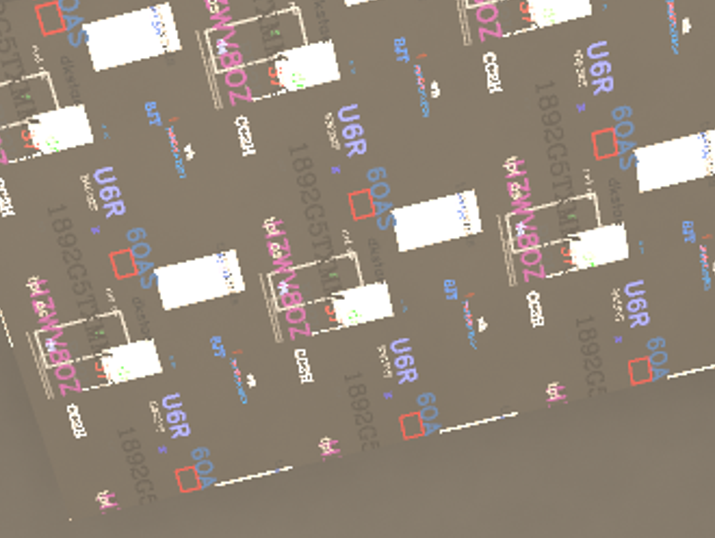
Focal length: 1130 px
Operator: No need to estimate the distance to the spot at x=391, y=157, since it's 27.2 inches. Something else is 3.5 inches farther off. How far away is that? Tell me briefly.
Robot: Going by the figure you gave, it's 30.7 inches.
